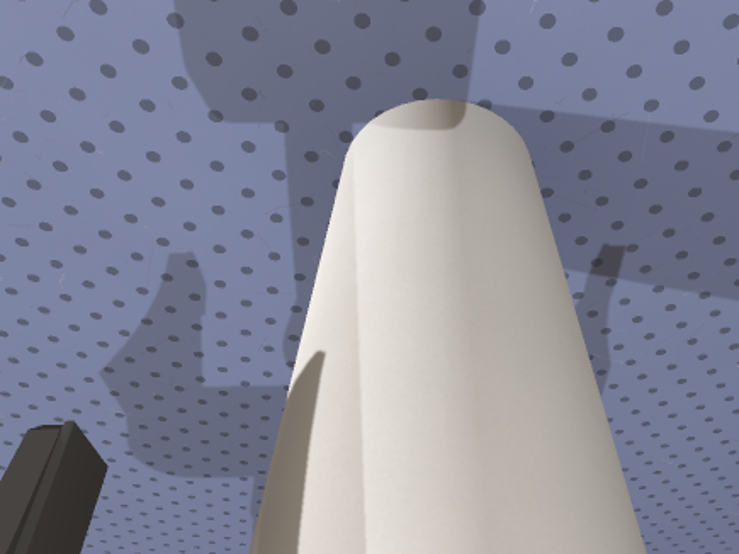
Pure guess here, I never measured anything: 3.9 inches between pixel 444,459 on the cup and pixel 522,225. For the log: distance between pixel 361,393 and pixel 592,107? 3.7 inches
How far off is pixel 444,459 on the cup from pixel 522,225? 2.3 inches
